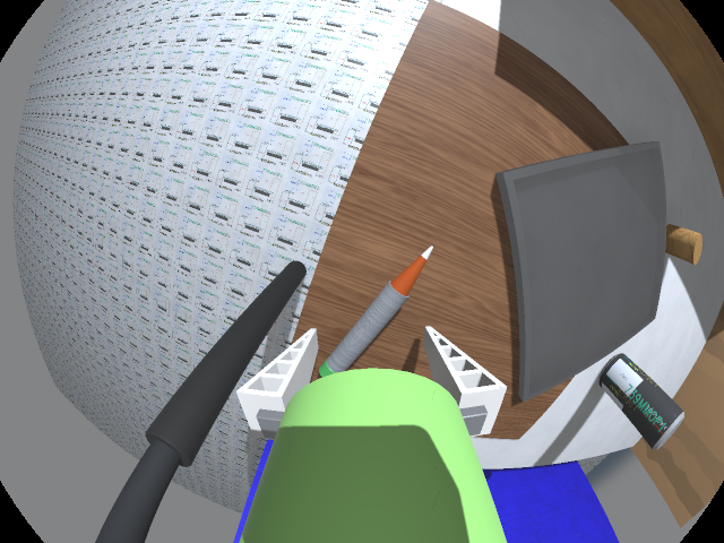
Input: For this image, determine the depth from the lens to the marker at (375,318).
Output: It's about 167 millimetres away.
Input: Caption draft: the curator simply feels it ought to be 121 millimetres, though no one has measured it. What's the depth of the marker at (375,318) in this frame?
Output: I'd estimate 167 millimetres.
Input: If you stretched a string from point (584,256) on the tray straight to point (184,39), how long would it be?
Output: I get 1706 millimetres.
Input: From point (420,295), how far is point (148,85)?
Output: My estimate is 1672 millimetres.
